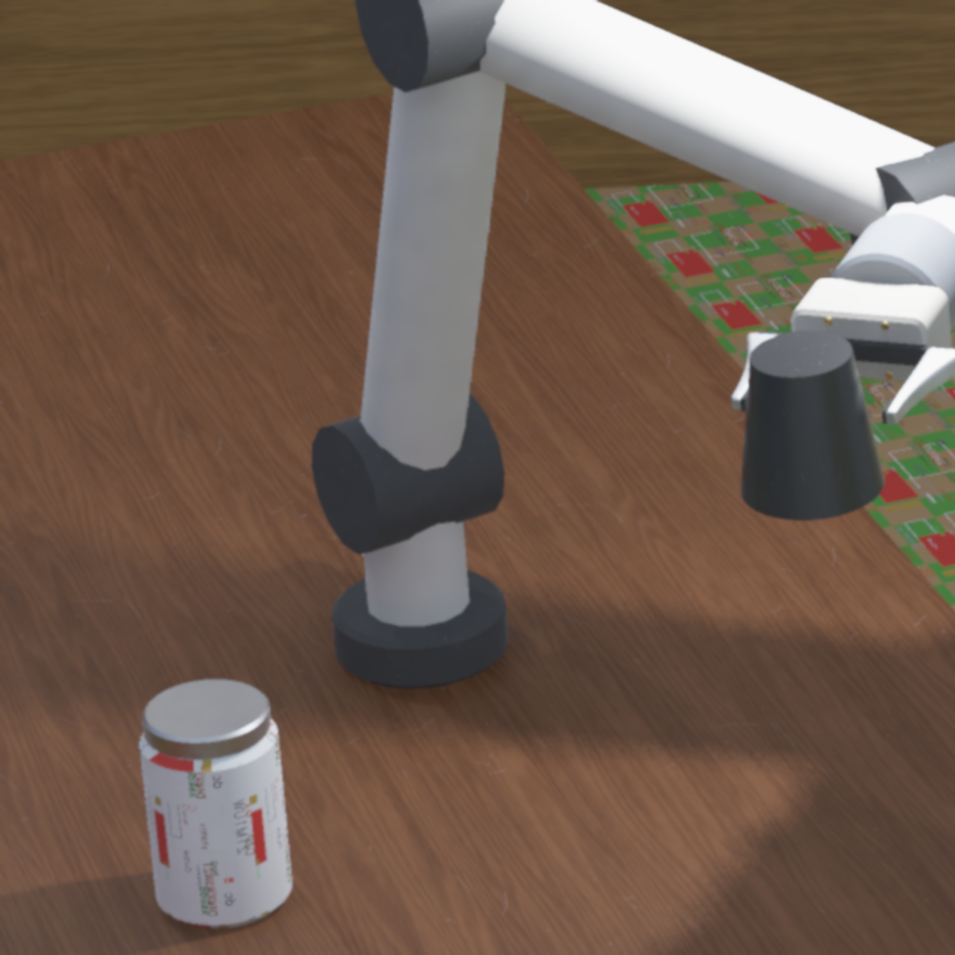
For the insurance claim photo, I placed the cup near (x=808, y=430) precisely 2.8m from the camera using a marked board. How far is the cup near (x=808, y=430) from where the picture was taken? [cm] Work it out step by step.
Distance from the camera ≈ 280.0 cm (your figure)
So the depth is 280.0 cm.
